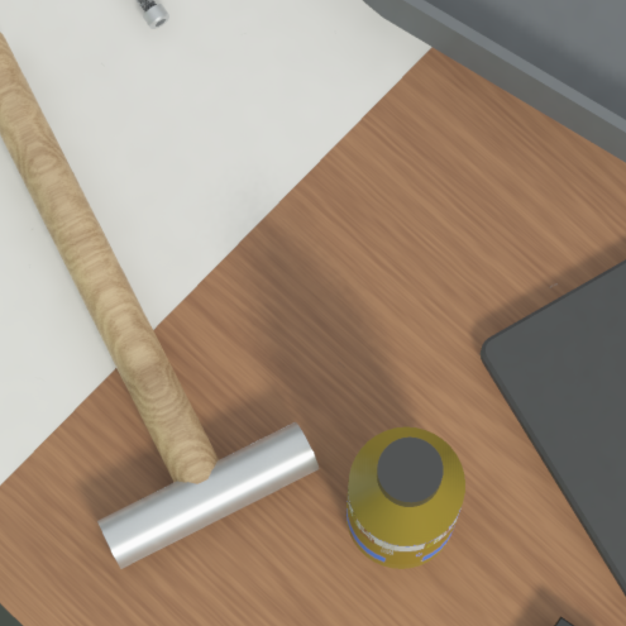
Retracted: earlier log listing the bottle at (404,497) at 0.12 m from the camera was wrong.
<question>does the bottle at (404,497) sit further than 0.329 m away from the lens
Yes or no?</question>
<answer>yes</answer>
